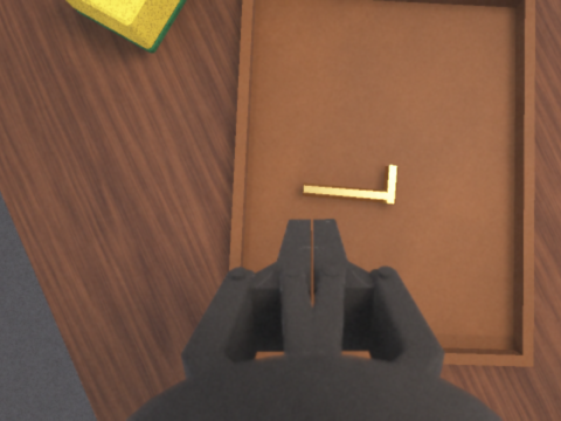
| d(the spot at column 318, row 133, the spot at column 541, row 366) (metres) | 0.241 |
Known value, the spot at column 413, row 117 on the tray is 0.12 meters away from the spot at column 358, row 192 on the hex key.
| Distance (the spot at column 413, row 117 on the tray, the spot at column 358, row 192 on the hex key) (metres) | 0.12 |
